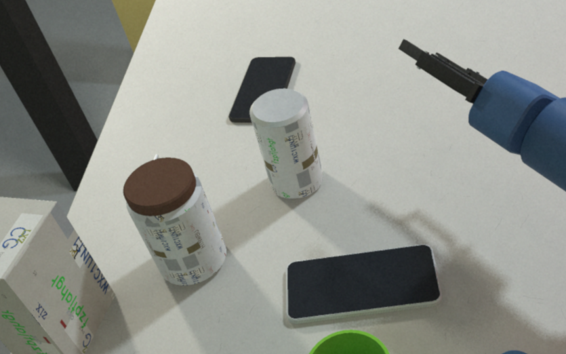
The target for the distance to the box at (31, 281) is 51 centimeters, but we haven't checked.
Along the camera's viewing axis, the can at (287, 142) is 75.7 centimeters out.
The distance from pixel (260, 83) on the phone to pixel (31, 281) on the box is 46.2 centimeters.
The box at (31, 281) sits 64.1 centimeters from the camera.
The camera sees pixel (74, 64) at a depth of 278.2 centimeters.
